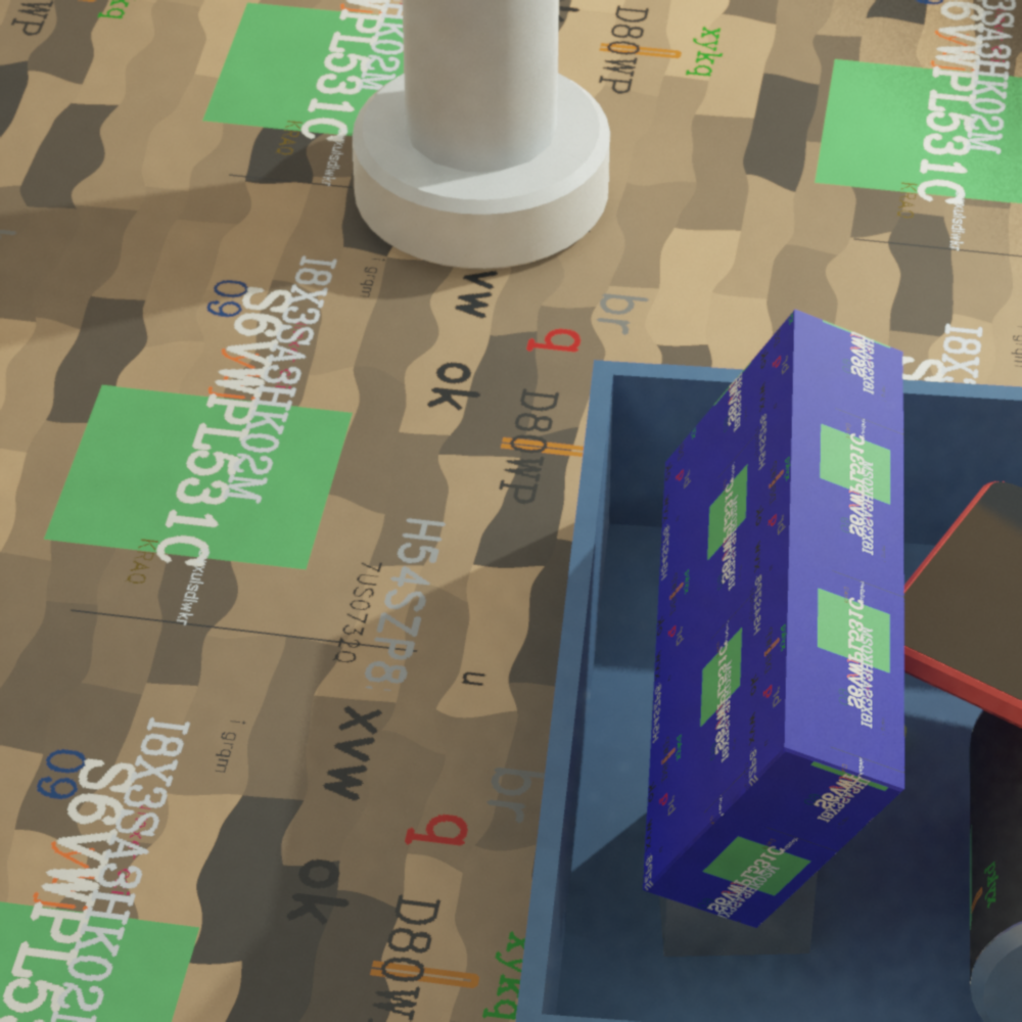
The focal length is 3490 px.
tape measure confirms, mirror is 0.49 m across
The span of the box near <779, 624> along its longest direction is 0.193 m.
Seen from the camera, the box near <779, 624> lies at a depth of 1.038 m.
